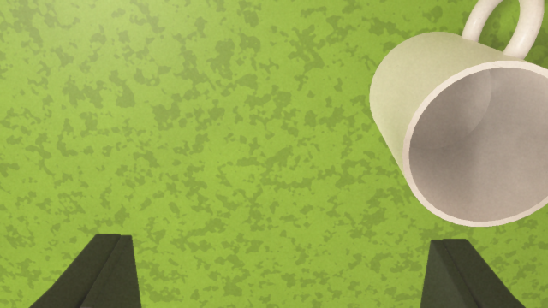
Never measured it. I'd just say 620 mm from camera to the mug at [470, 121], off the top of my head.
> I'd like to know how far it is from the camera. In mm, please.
322
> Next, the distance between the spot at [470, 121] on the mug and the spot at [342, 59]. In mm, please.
99
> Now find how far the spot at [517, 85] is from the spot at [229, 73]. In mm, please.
178
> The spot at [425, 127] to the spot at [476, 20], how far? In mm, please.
80
